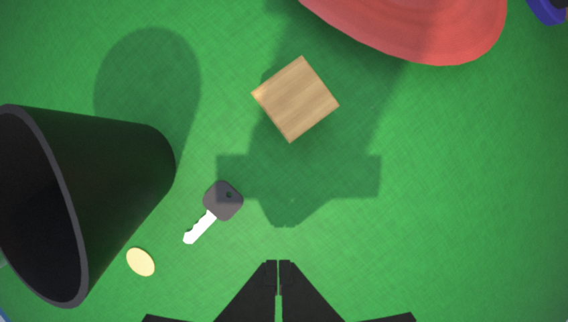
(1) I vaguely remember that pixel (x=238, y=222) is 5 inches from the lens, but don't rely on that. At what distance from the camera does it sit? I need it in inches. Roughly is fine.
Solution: 6 inches.
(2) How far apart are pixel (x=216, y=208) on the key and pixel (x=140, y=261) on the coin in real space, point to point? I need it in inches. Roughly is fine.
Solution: Roughly 3 inches in a straight line.
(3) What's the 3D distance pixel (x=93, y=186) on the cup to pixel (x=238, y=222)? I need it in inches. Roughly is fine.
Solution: About 4 inches.
